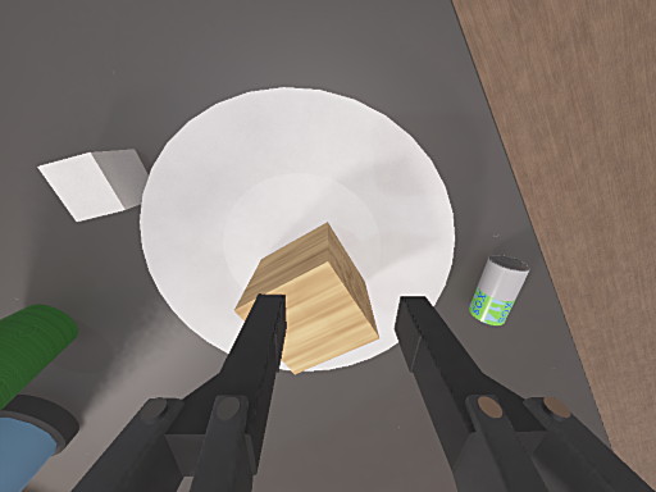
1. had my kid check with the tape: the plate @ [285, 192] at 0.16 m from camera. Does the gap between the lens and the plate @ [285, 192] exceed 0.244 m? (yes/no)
no
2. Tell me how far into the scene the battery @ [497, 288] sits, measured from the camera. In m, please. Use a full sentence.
The range from the camera to the battery @ [497, 288] is 0.171 m.
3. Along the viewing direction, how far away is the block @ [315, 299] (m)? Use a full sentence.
The block @ [315, 299] is at a depth of 0.125 m.
